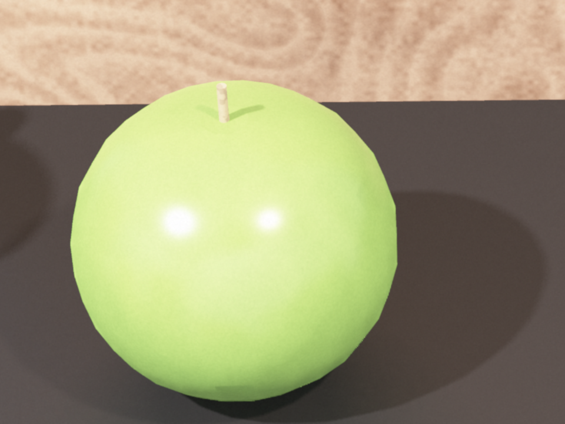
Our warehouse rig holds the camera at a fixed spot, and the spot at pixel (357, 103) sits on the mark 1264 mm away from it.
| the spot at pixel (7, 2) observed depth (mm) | 1246 |
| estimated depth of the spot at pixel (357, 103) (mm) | 1264 |
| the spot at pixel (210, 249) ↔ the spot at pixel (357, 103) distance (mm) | 217 |
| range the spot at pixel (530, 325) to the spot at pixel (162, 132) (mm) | 160 |
